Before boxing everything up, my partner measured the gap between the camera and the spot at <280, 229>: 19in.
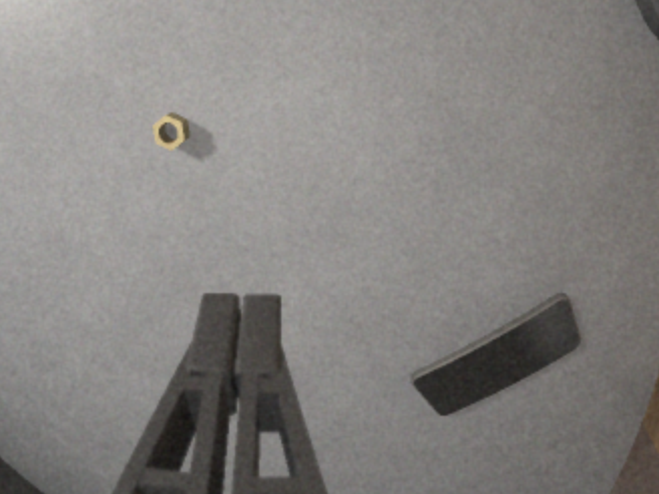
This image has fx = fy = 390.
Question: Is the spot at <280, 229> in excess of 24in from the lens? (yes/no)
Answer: no

